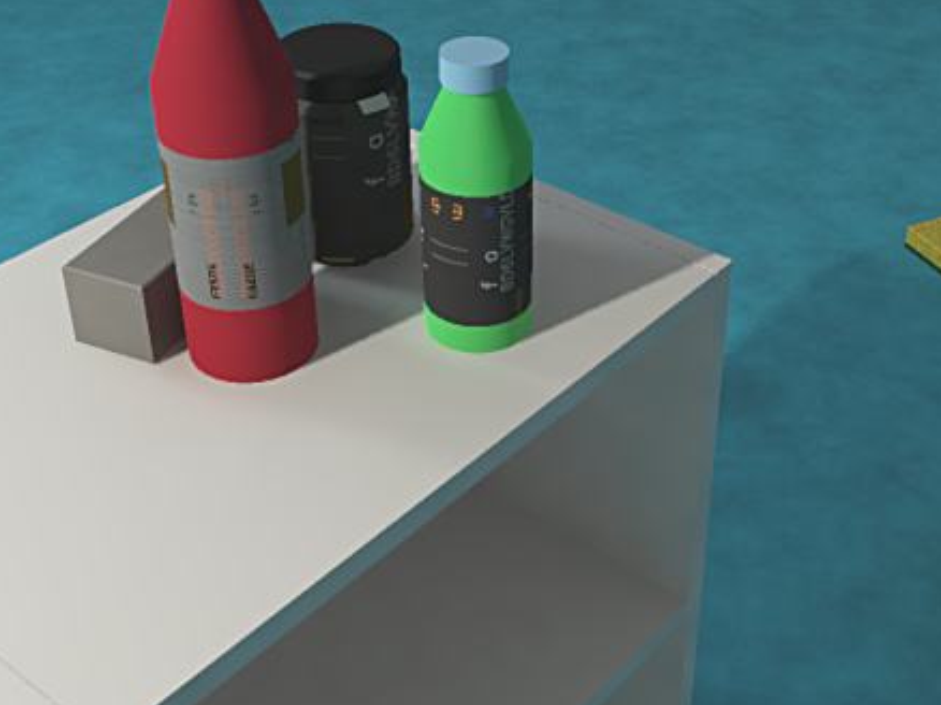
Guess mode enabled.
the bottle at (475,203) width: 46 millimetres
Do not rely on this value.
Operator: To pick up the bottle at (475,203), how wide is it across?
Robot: Something like 49 millimetres.
